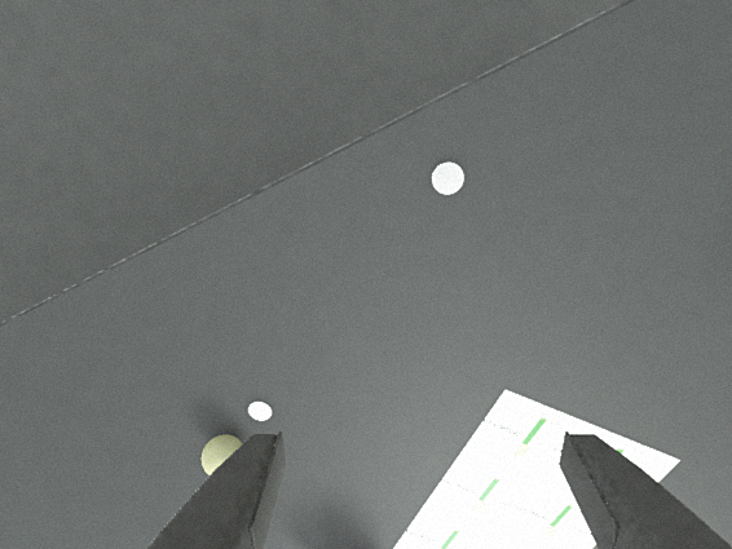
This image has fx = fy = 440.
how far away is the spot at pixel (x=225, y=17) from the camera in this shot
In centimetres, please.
101.8

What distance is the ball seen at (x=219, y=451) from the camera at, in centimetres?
44.7

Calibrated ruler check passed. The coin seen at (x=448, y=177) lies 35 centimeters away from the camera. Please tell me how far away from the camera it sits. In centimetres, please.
35

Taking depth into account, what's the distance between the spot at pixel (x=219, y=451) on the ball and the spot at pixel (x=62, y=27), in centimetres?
108.7

